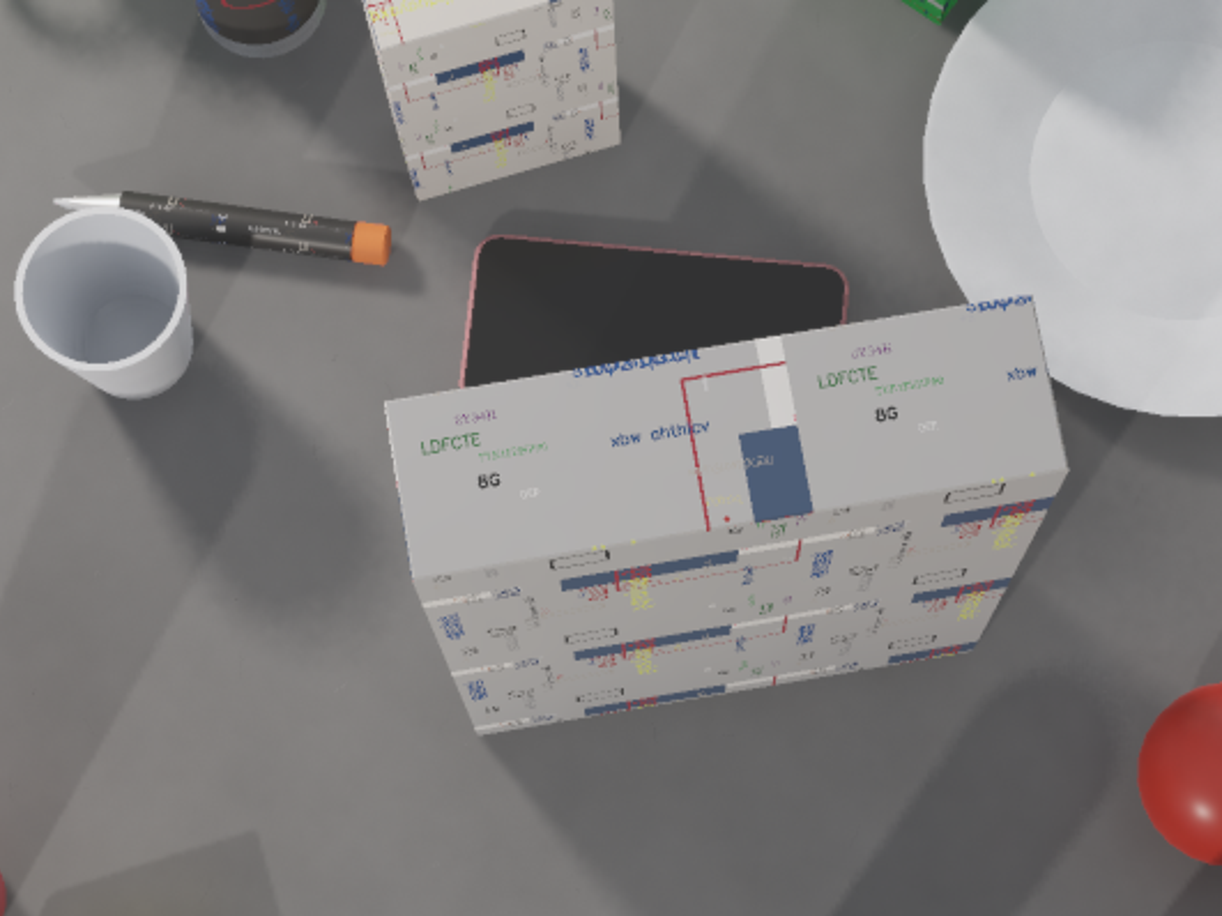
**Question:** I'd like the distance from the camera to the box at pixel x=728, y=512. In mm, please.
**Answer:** 911 mm

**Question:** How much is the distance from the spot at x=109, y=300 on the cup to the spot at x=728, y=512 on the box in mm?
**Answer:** 428 mm

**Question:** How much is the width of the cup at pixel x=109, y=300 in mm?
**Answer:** 78 mm

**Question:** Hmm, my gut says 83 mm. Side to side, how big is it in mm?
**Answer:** 78 mm

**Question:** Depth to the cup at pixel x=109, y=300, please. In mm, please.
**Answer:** 1242 mm

